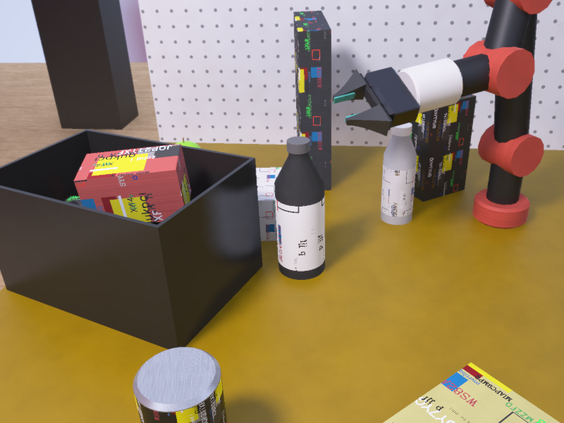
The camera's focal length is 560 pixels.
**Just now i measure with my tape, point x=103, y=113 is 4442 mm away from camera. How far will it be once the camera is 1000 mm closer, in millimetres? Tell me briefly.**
It works out to 3442 mm.

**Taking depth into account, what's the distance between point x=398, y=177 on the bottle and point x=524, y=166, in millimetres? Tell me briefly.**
It comes to 221 mm.

